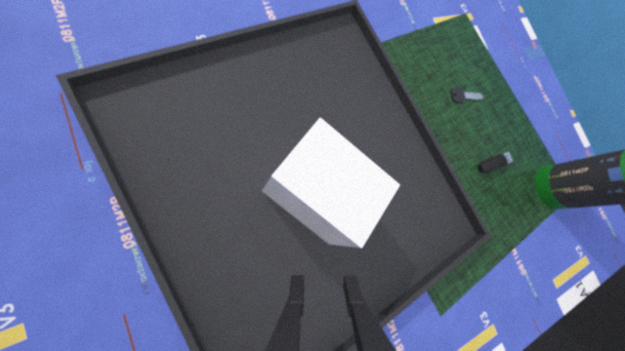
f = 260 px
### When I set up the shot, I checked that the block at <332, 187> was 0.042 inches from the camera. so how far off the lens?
0.042 inches can't be right. It looks like about 6.7 inches.

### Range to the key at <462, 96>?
I'd estimate 12.1 inches.

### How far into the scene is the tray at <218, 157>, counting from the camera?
8.4 inches or so.

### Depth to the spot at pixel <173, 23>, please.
It's about 9.1 inches away.

